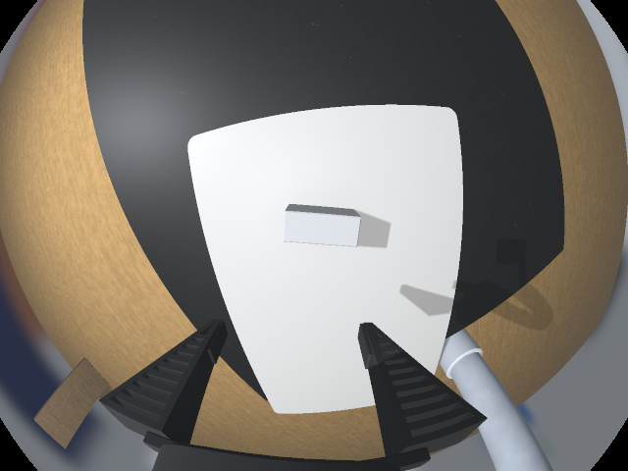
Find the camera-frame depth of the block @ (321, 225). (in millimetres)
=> 218 mm
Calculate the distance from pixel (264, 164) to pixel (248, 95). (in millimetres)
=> 87 mm
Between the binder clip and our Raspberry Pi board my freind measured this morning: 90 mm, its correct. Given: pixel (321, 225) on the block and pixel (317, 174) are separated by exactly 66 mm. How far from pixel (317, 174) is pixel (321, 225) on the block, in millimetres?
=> 66 mm
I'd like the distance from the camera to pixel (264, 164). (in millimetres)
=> 244 mm
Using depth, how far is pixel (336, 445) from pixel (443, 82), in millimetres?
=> 2837 mm
